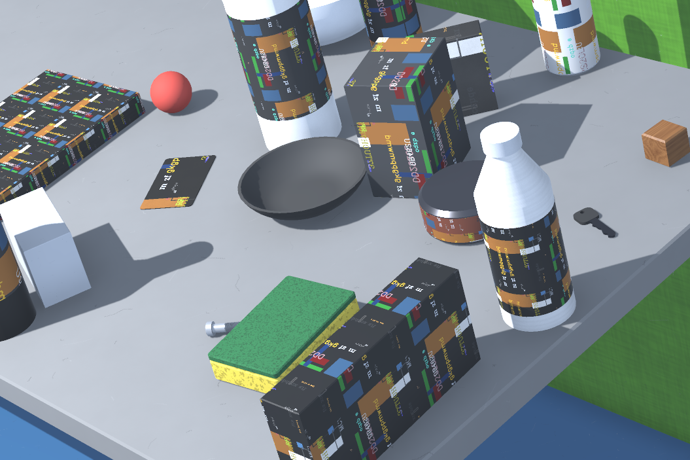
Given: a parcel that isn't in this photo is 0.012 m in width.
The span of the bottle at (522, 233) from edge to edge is 0.06 m.
